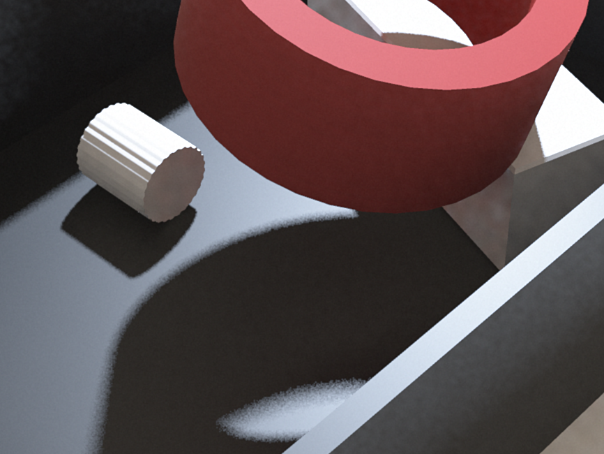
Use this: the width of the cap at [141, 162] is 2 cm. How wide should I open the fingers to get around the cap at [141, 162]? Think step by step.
Physical span = 2.0 cm (as stated)
Answer: 2.0 cm
